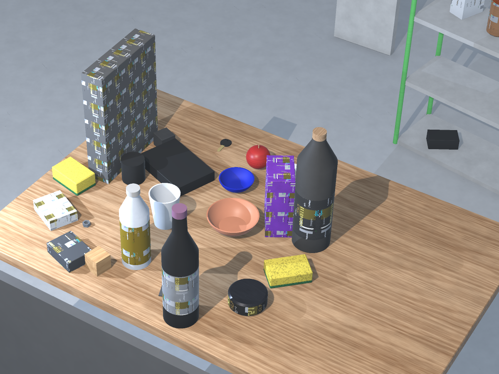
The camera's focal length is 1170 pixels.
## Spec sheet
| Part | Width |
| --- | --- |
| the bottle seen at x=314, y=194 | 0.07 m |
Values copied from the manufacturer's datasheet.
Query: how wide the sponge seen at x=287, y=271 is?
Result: ~0.05 m
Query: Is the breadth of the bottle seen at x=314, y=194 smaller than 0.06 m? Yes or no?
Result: no
